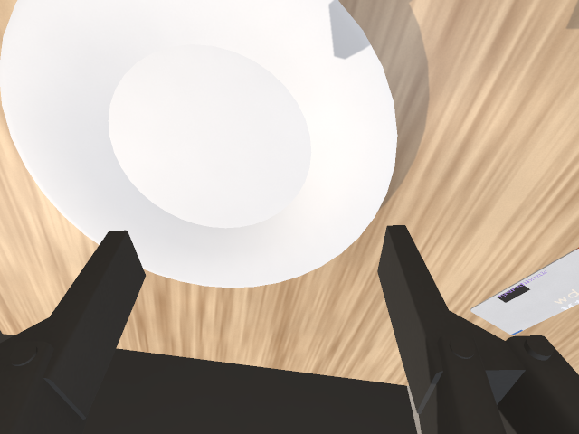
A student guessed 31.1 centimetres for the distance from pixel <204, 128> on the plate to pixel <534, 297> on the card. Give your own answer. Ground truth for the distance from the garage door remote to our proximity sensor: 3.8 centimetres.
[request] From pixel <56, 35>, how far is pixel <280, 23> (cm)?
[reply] Approximately 9 cm.
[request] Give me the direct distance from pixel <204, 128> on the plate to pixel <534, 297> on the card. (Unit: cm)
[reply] Approximately 25.1 cm.
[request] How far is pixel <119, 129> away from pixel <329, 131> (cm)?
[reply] Approximately 10.5 cm.
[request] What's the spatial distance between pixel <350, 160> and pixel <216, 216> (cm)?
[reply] Approximately 8.7 cm.
